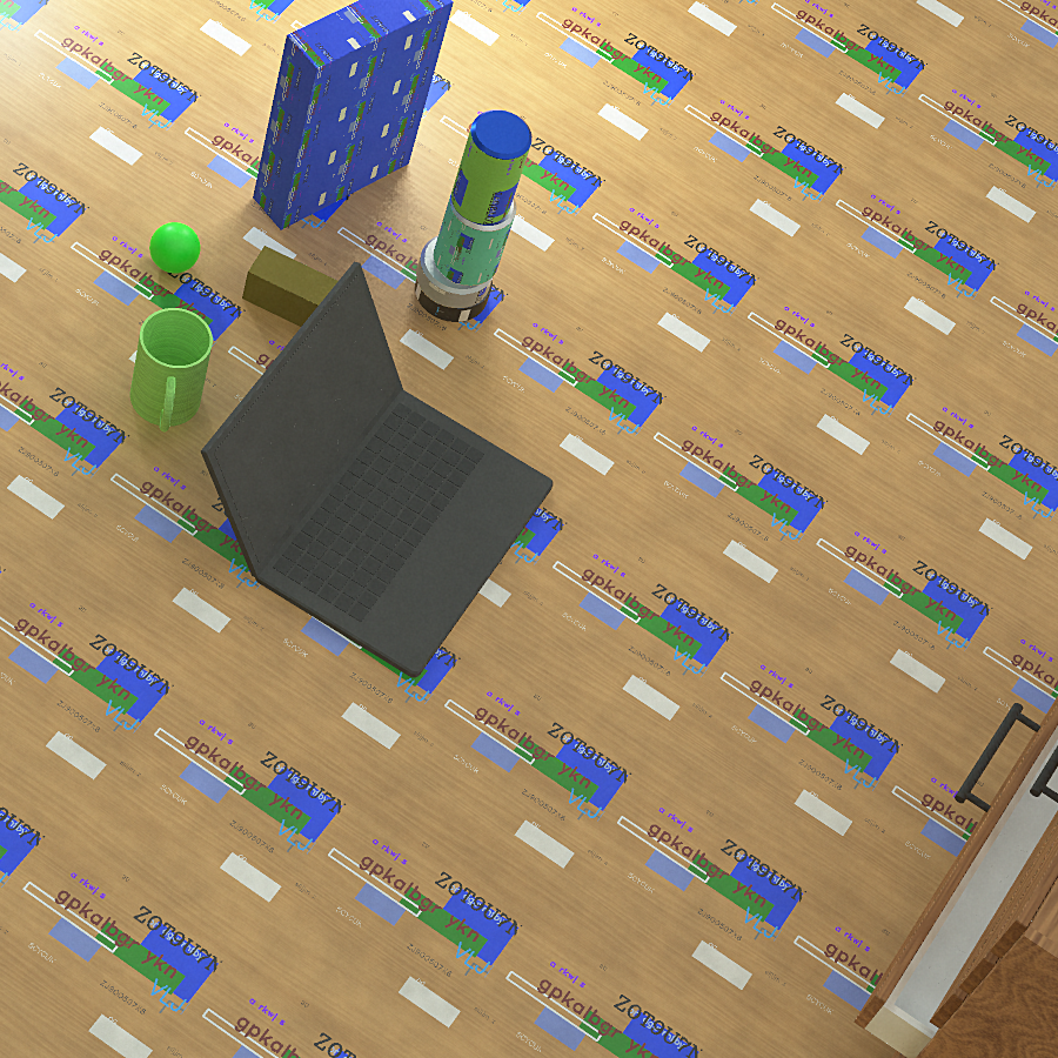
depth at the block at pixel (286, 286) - 3.26 m
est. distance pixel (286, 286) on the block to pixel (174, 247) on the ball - 0.13 m
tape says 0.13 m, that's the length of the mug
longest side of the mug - 0.13 m
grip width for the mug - 0.08 m
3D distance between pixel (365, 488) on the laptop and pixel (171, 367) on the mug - 0.26 m
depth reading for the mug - 3.18 m
